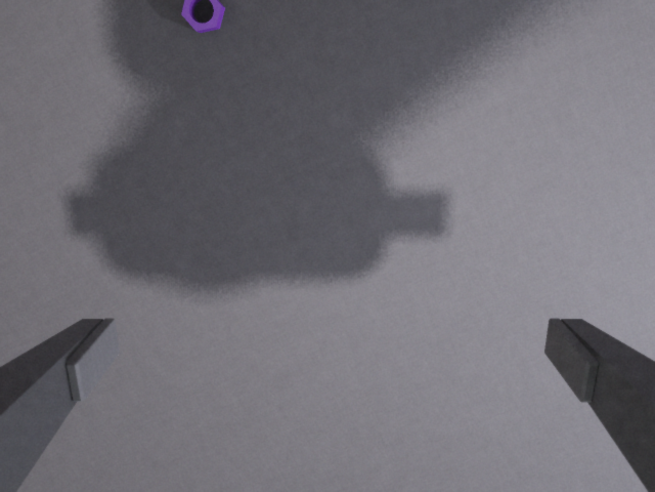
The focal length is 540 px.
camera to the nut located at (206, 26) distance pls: Around 19.2 cm
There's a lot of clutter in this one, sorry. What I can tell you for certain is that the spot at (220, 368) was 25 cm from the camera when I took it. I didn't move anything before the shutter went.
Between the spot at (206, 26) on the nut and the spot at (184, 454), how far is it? Around 19.6 cm
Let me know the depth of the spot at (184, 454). Around 26.4 cm
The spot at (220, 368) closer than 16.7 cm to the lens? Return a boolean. False
